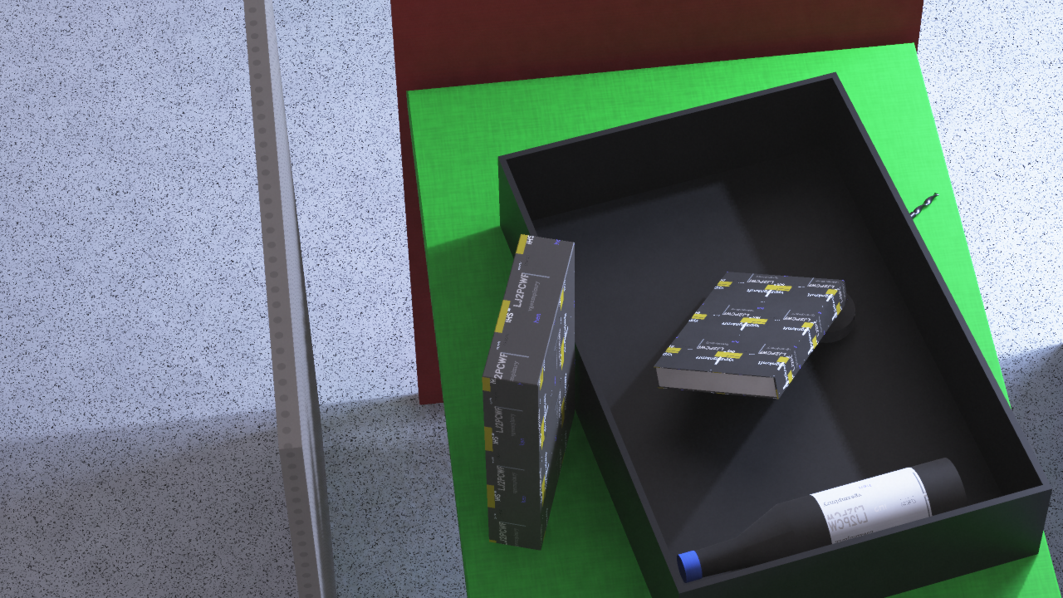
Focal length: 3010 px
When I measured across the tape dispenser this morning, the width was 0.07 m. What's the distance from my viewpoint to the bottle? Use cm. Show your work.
Physical size ≈ 5.6 cm
Edges: (811, 494), (826, 545)
Size in the image = √((826 − 811)² + (545 − 494)²) = 53 px
Depth = focal length × physical size / size in the image = 3010 × 5.6 / 53 = 318.0 cm
